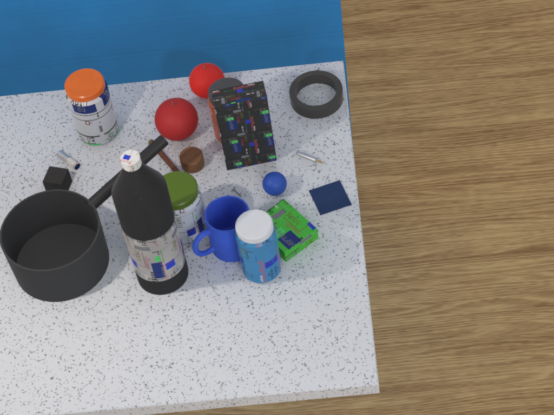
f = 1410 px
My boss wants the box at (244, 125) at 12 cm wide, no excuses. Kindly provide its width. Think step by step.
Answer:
Depth ≈ 242.1 cm
Endpoints: (219, 130), (270, 120)
Span in pixels = sqrt((270 - 219)^2 + (130 - 120)^2) = 52 px
Physical span = depth * span in pixels / focal length = 242.1 * 52 / 1410 = 8.9 cm
